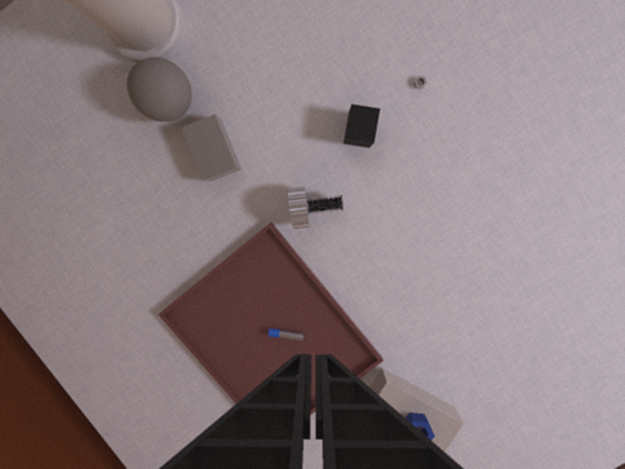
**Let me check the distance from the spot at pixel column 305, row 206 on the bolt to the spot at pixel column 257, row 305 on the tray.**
Approx. 149mm

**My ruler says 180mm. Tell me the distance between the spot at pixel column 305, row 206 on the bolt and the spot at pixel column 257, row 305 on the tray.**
180mm

